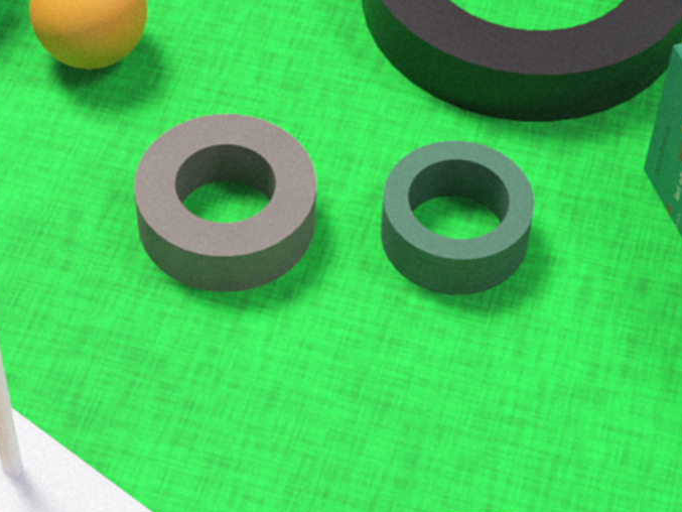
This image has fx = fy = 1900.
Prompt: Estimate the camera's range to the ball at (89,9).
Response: ~62.2 cm.

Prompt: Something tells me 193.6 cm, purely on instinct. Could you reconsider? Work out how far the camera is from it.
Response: ~62.2 cm.

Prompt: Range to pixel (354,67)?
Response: ~65.7 cm.

